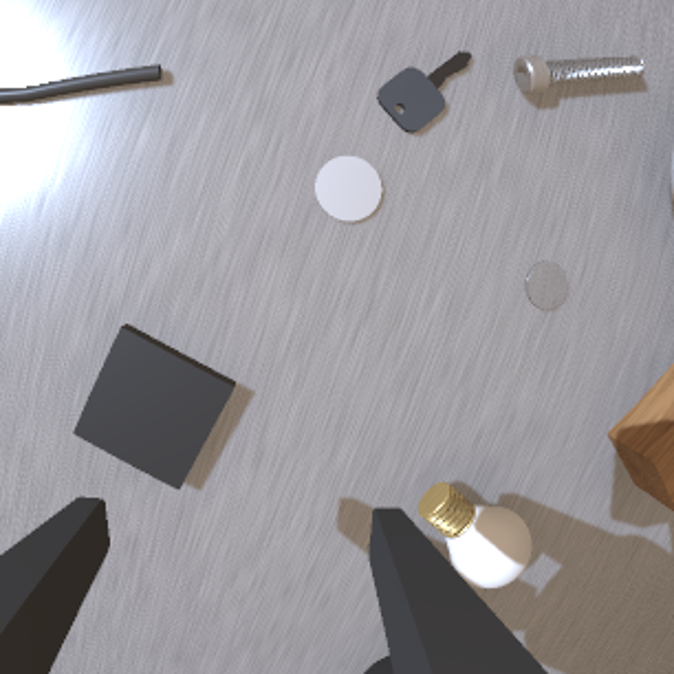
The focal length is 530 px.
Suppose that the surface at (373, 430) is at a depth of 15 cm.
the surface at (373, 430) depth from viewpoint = 15 cm
